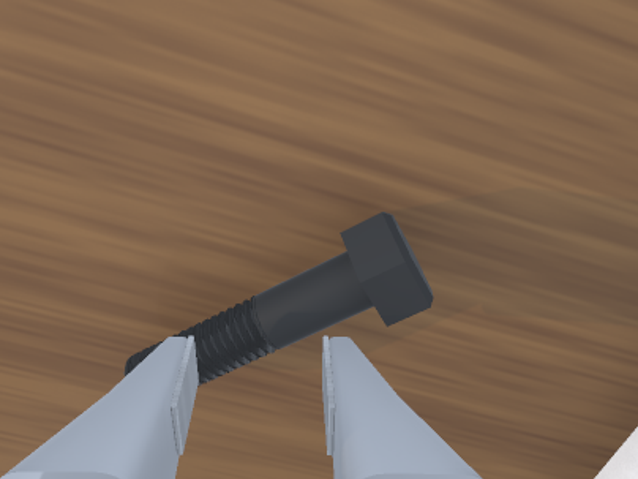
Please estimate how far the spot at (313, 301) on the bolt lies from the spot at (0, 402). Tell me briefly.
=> Close to 14.1 centimeters.
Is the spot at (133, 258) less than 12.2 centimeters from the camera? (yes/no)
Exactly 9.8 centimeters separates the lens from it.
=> Yes
